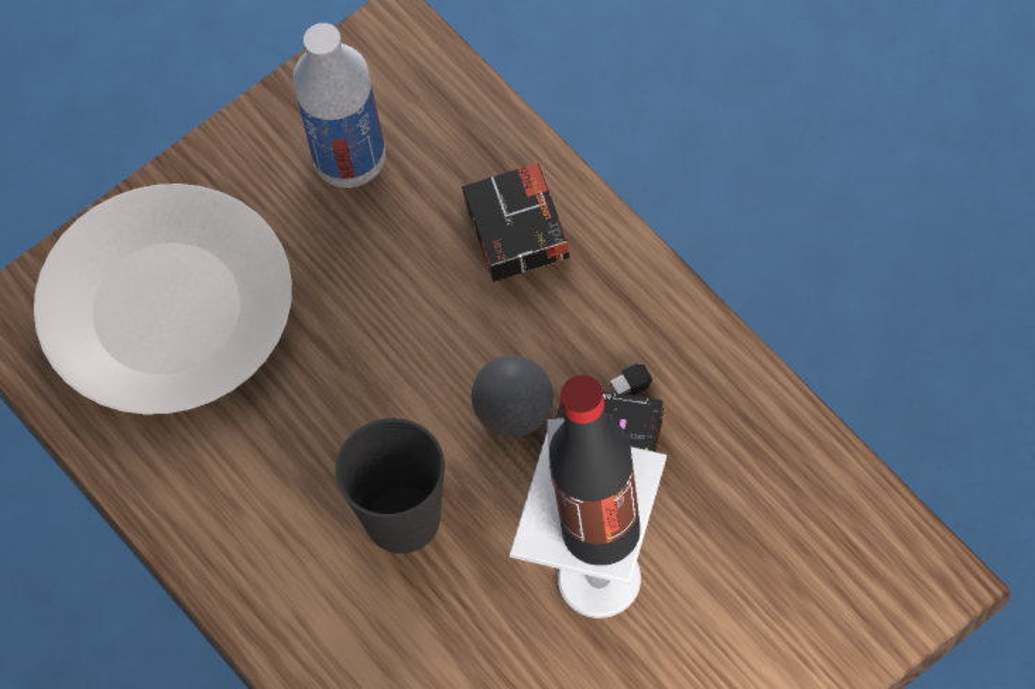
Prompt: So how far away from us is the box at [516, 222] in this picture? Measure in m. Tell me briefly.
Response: About 3.2 m from the camera.

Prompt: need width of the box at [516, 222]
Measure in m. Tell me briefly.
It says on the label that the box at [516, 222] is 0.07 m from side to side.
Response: 0.07 m wide.

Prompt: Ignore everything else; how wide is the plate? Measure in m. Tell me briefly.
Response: 0.23 m wide.

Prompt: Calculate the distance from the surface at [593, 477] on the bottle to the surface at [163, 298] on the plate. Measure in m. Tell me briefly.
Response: It comes to 0.6 m.

